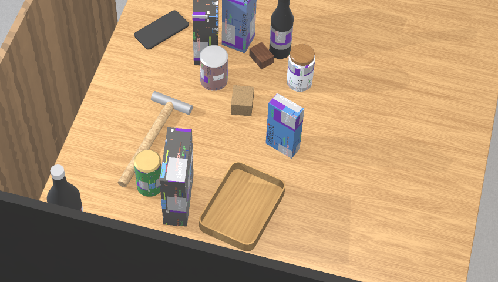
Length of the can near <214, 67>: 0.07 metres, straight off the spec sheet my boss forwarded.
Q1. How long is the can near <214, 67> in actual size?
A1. It's 0.07 metres long.

